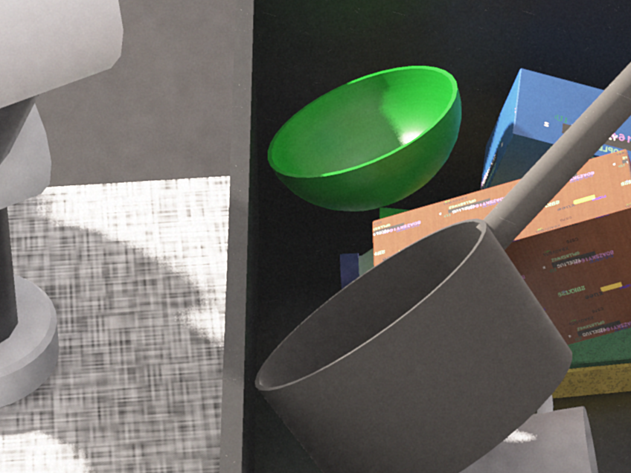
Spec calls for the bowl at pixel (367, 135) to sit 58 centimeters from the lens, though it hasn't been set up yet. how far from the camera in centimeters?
191

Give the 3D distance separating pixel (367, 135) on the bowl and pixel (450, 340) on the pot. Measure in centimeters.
39

